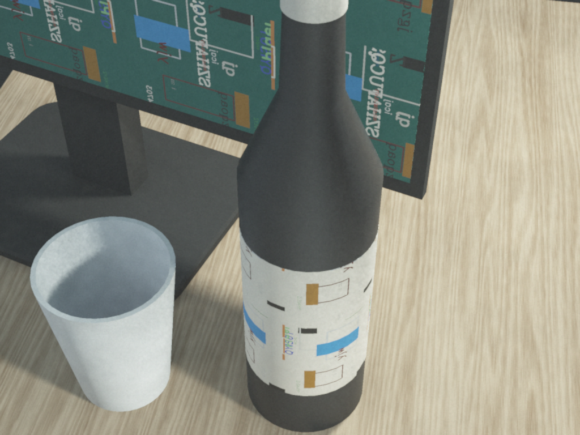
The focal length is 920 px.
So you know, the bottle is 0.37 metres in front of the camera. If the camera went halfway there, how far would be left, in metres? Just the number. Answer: 0.185
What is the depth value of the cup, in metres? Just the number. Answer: 0.488
